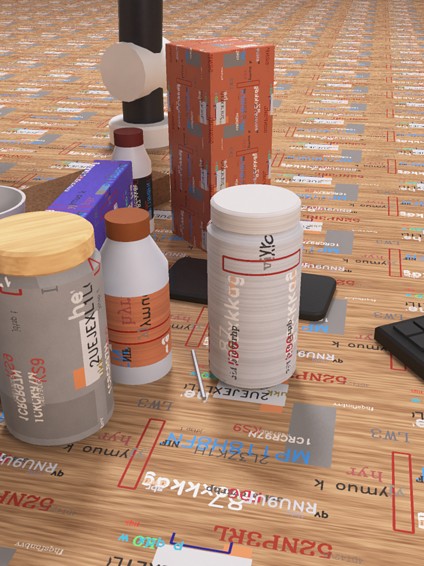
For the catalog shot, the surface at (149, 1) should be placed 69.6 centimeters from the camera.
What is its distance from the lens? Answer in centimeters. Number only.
94.8
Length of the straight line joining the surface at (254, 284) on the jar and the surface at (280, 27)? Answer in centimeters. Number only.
207.5
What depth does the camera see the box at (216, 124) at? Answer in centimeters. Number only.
63.1
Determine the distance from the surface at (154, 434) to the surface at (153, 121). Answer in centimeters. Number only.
67.4
